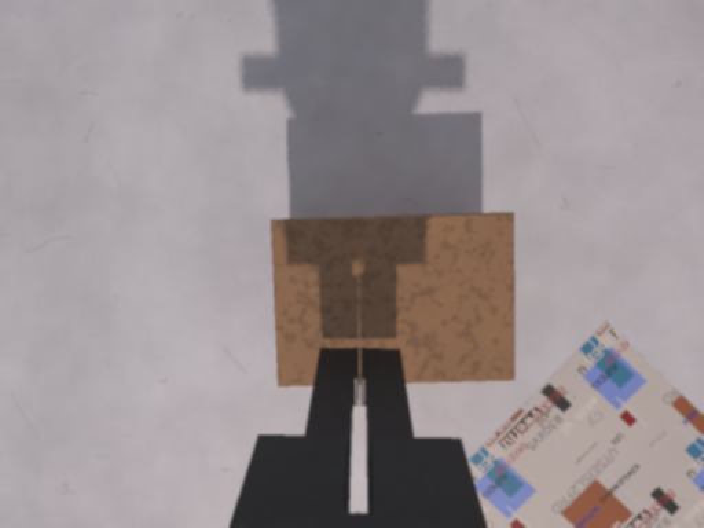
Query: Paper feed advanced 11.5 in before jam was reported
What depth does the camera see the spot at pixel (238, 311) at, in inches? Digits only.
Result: 9.5
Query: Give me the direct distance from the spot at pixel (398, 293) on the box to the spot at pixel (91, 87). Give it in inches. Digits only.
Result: 7.2
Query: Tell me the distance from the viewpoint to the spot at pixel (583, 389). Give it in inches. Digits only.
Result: 9.6
